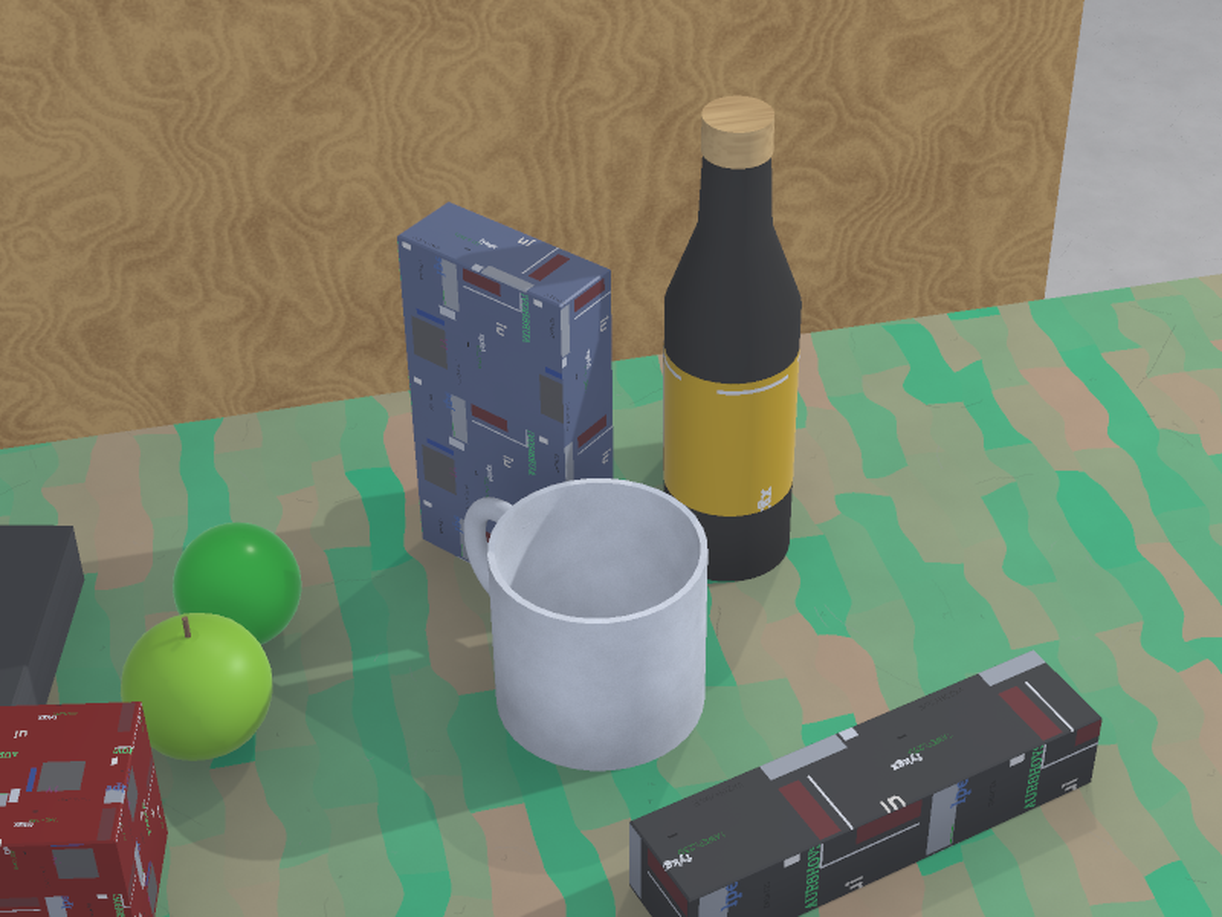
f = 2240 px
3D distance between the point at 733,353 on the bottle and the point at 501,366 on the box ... 0.1 m
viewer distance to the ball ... 0.97 m
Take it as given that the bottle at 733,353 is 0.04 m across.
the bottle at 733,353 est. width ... 0.04 m
